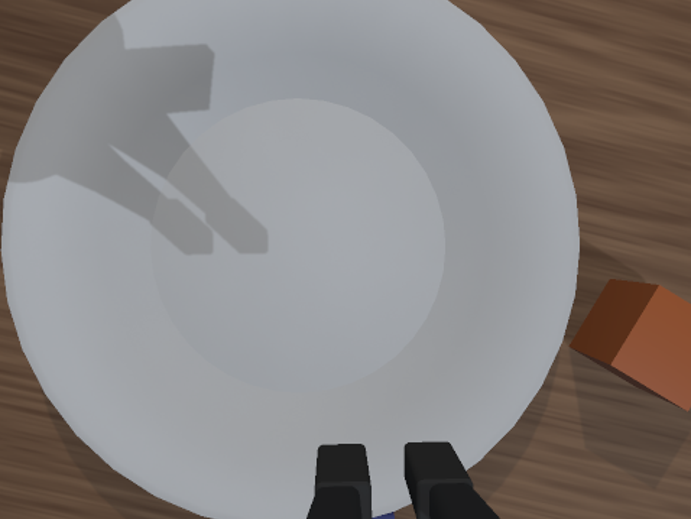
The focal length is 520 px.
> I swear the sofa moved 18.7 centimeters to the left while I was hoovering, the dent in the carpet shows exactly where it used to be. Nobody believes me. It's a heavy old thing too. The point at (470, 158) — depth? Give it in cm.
18.3
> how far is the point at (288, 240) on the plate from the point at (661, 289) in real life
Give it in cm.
12.5
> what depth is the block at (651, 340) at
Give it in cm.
16.6
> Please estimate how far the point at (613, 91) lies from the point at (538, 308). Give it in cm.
8.8
